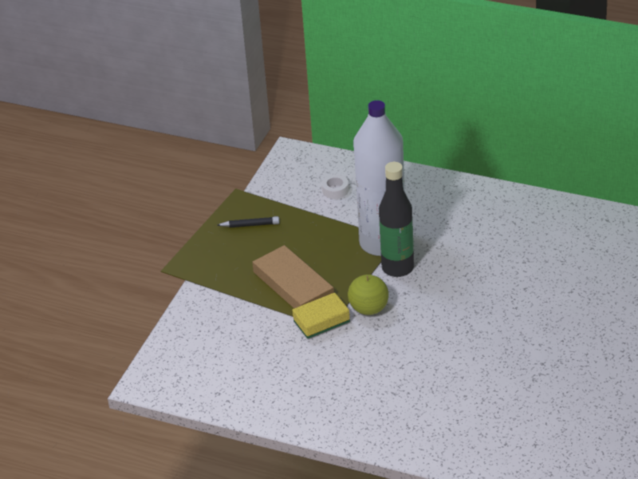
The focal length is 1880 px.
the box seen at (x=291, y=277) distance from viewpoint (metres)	3.38
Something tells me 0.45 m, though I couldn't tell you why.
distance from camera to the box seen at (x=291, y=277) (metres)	3.38
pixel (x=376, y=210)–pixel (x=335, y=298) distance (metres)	0.18
